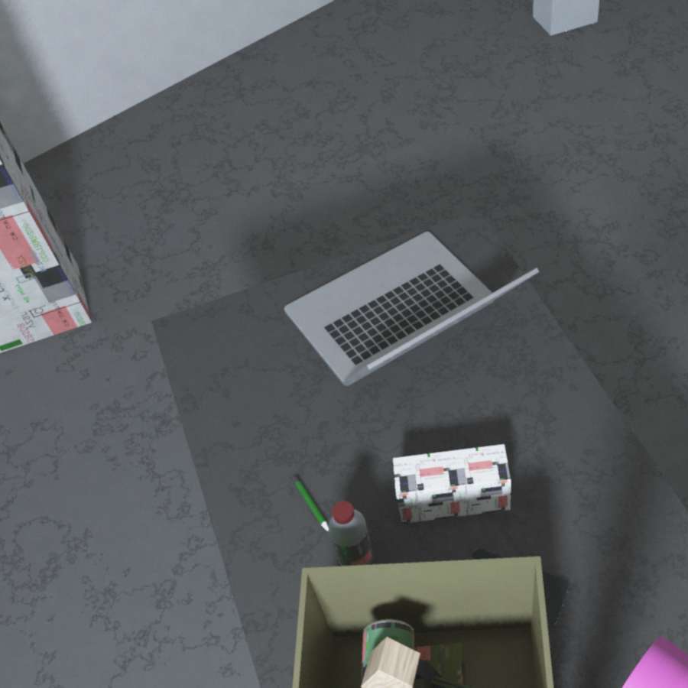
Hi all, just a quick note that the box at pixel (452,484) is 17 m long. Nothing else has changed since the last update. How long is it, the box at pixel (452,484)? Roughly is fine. It looks closer to 17 cm, so I'd double-check that 17 m.
